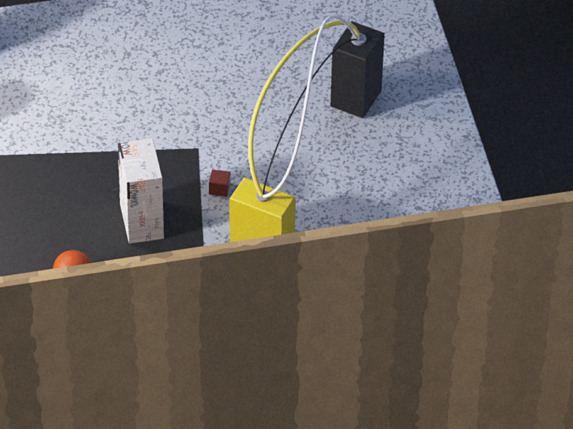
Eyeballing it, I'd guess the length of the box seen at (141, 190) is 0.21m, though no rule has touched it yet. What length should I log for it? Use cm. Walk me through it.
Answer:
Depth ≈ 504.7 cm
Edges: (138, 140), (143, 241)
Size in pixels = √((143 - 138)² + (241 - 140)²) = 101 px
Focal length ≈ 2920 px
Real size = depth × size in pixels / focal length = 504.7 × 101 / 2920 = 17.5 cm
